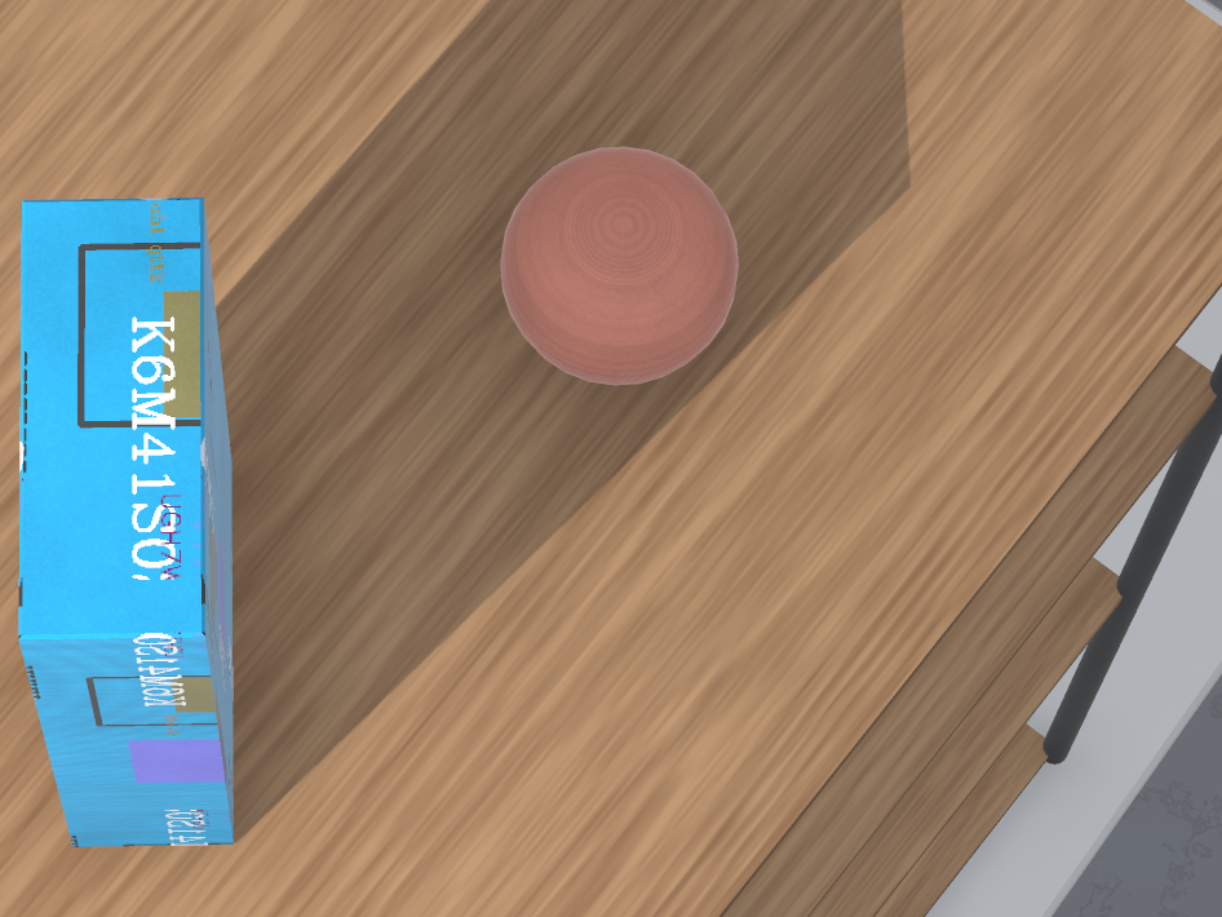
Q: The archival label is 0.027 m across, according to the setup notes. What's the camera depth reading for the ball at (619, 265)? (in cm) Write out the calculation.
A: True size ≈ 5.6 cm
Edge pixels: (535, 349), (702, 182)
Apparent size = √((702 − 535)² + (349 − 182)²) = 236 px
Focal length ≈ 5190 px
Distance = focal length × true size / apparent size = 5190 × 5.6 / 236 = 123.2 cm
